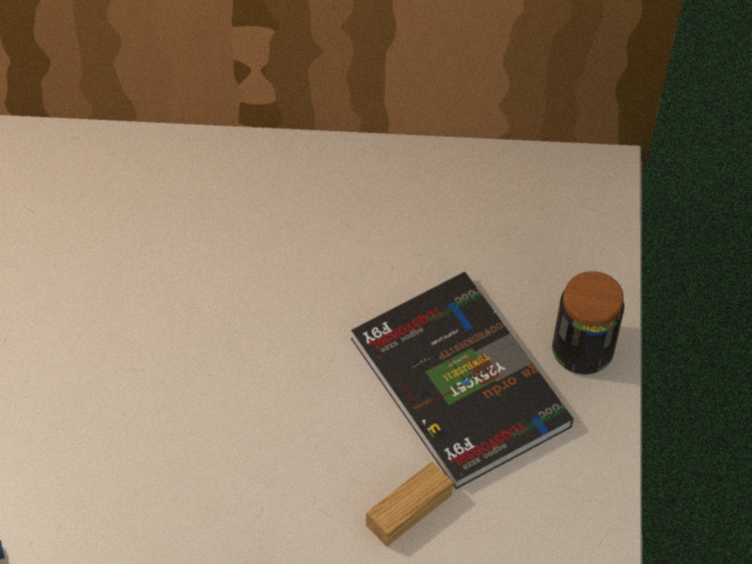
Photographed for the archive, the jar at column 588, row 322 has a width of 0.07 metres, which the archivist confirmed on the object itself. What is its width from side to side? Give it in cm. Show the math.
Actual span = 7.0 cm (as stated)
There's nothing to calculate: the width is 7.0 cm.
